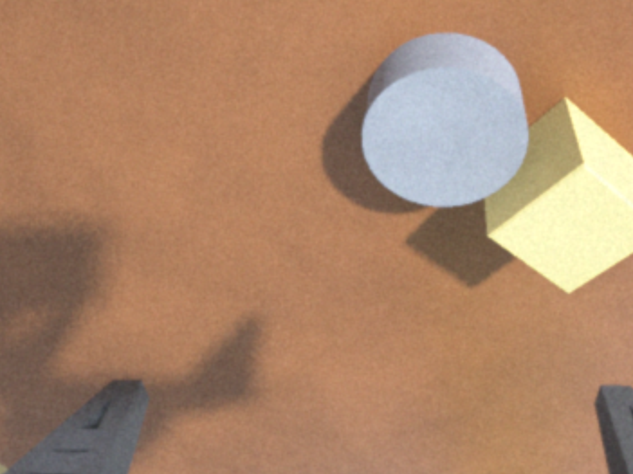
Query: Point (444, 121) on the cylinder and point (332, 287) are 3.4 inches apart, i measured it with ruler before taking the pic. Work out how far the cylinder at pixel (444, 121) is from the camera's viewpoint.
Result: 6 inches.
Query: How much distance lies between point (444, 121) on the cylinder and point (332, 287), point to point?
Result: 3.4 inches.
